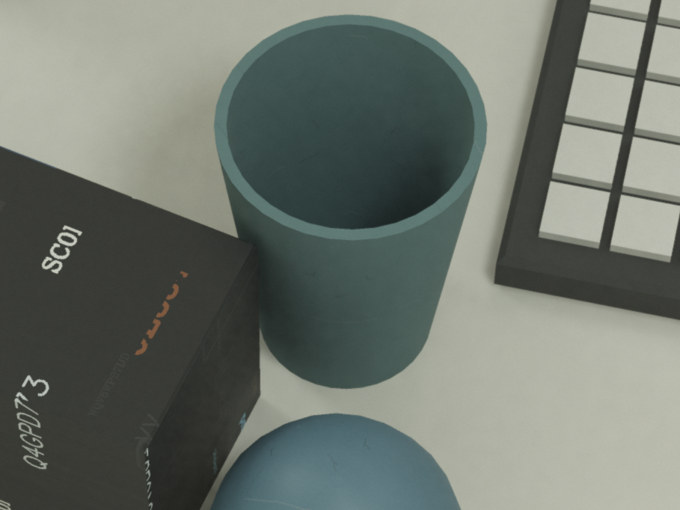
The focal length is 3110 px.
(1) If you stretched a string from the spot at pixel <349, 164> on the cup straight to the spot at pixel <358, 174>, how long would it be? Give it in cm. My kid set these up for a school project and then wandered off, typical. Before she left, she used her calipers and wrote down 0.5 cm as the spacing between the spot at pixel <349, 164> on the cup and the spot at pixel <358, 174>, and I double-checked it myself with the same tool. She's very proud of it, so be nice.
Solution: 0.5
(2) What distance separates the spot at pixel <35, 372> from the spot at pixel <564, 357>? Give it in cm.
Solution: 18.1
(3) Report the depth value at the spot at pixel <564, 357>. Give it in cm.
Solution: 93.1
